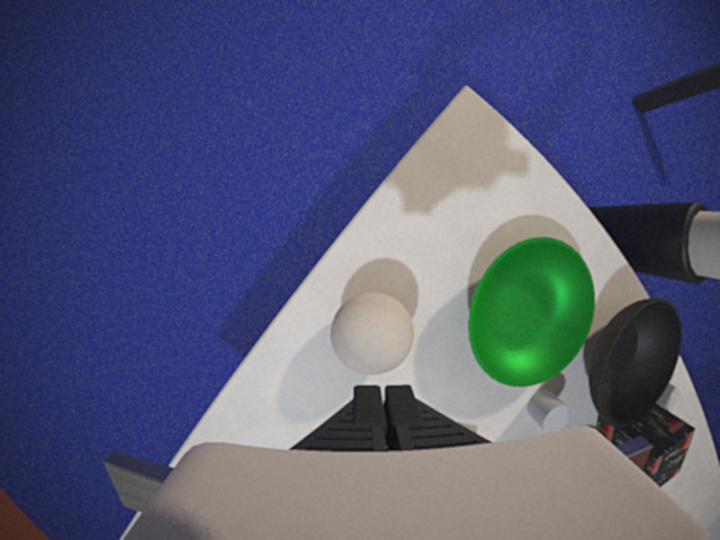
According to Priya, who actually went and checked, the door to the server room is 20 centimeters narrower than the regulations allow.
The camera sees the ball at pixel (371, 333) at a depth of 17.7 centimeters.
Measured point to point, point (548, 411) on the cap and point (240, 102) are 123.9 centimeters apart.
